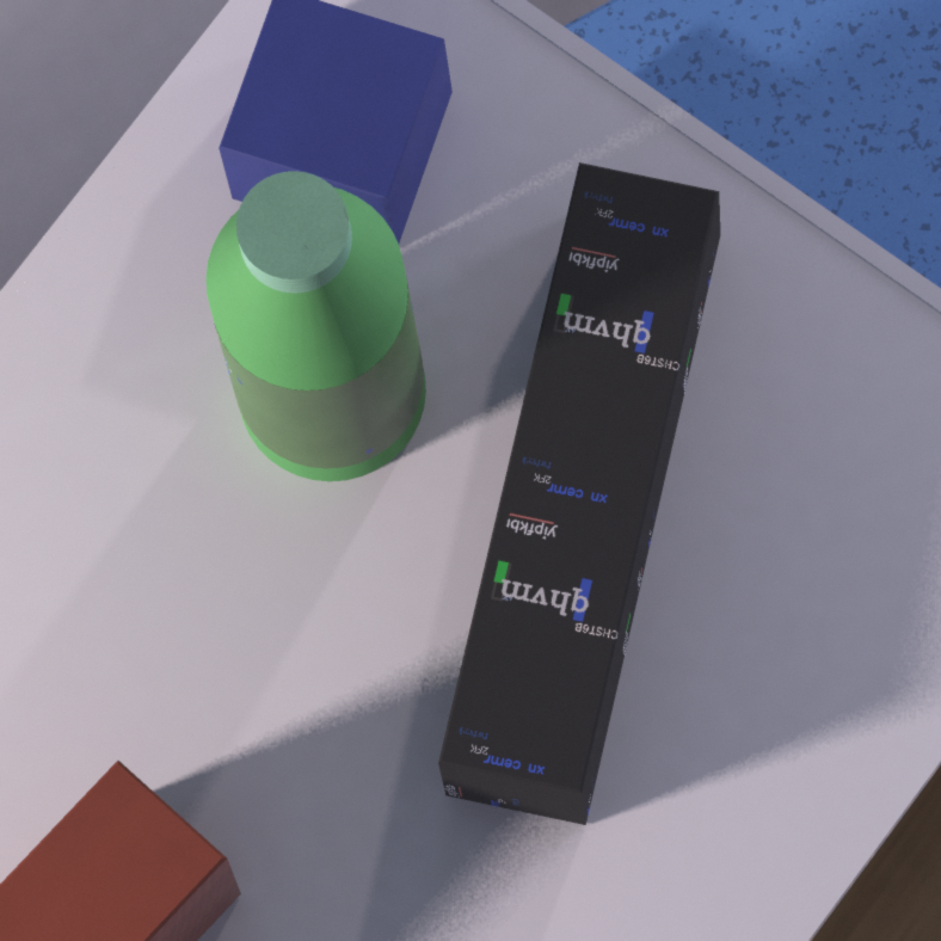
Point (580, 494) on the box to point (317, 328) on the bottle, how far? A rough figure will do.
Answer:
11 centimeters
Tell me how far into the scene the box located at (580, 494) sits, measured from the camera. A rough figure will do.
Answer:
196 centimeters
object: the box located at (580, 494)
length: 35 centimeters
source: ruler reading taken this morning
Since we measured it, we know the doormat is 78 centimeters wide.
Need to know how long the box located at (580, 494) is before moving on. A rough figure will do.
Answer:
35 centimeters
